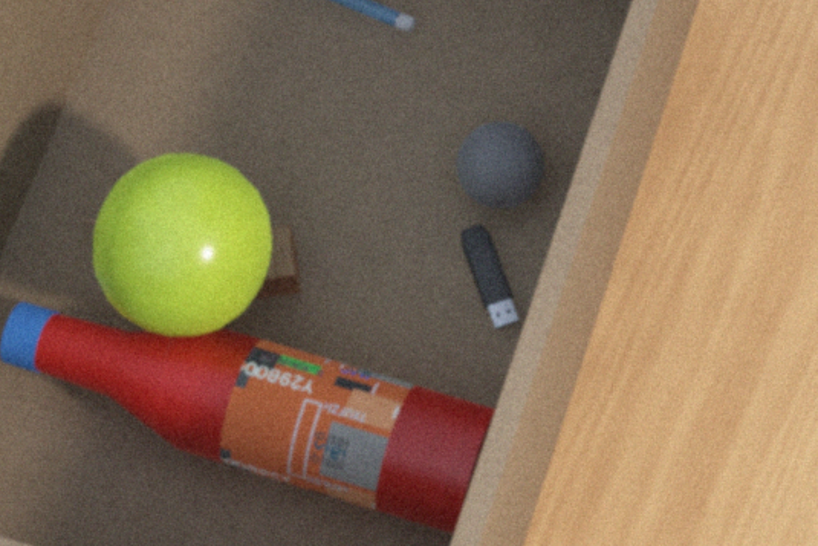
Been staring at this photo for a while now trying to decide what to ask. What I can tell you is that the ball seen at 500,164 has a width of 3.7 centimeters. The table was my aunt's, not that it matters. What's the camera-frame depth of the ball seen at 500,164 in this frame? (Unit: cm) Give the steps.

Actual span = 3.7 cm, as given
Edge pixels: (469, 134), (529, 195)
Apparent span = √((529 − 469)² + (195 − 134)²) = 86 px
Focal length ≈ 2330 px
Depth = focal length × actual span ÷ apparent span = 2330 × 3.7 ÷ 86 = 100.2 cm
